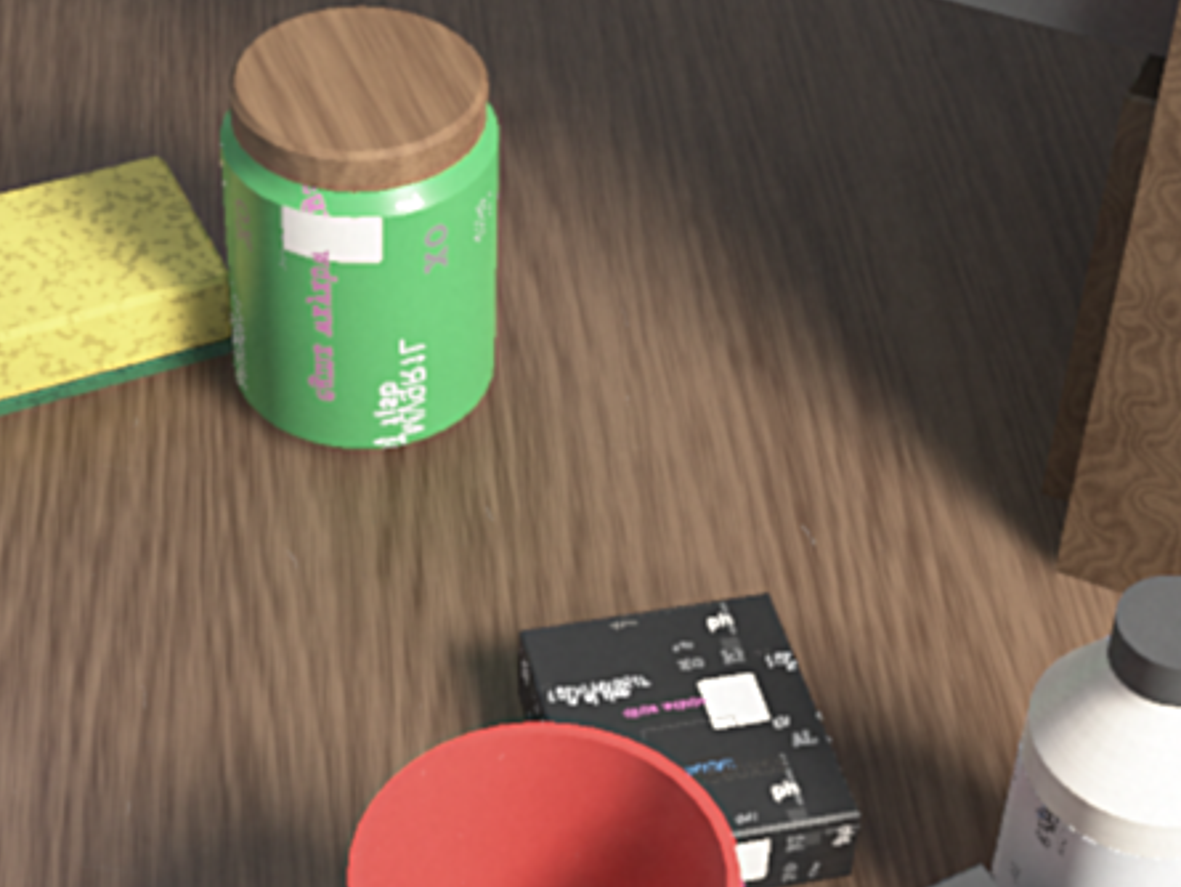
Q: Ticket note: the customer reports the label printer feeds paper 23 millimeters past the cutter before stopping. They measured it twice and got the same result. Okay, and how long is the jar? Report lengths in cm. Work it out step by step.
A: Depth ≈ 82.8 cm
Opposite edges: (359, 9), (359, 447)
Size in the image = 447 - 9 = 438 px
Focal length ≈ 2730 px
Actual size = depth * size in the image / focal length = 82.8 * 438 / 2730 = 13.3 cm
